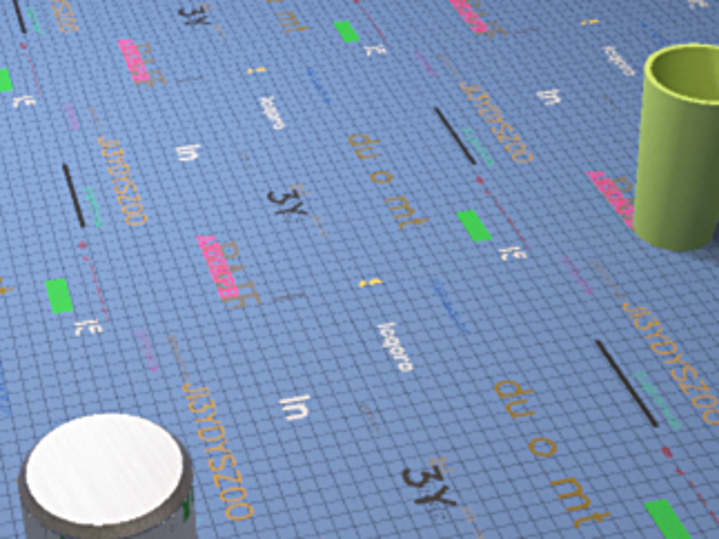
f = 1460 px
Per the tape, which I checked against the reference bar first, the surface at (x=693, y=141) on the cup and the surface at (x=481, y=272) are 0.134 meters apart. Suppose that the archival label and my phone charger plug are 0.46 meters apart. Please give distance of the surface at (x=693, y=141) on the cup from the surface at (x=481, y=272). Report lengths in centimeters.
13.4 cm

